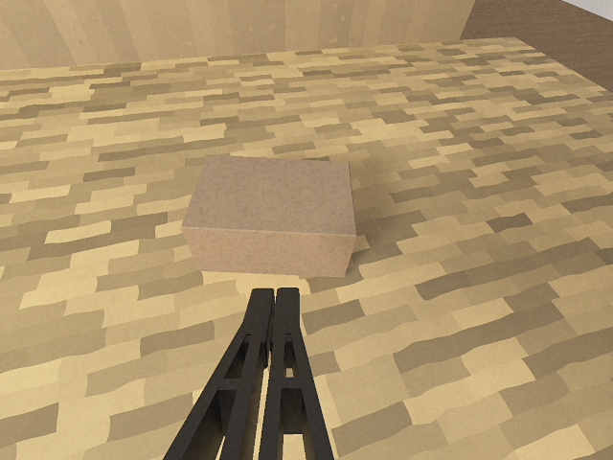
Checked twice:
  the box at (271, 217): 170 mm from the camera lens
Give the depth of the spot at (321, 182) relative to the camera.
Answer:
190 mm
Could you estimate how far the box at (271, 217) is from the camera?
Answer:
170 mm
